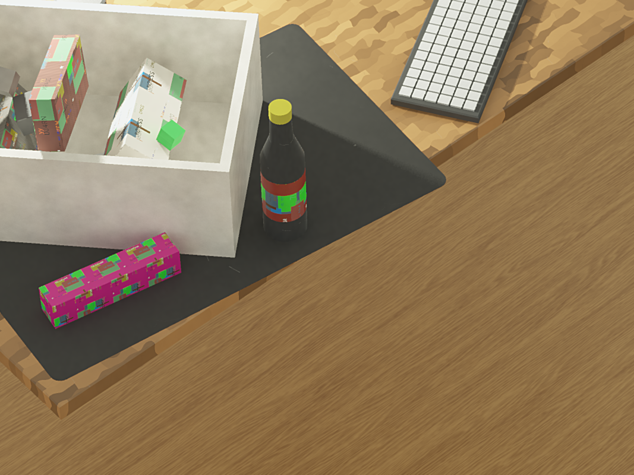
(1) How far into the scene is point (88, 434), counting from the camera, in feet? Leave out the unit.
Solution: 14.9
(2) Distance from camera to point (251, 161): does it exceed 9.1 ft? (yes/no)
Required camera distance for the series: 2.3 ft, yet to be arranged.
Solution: Yes.
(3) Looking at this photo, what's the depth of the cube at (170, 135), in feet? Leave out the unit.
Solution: 12
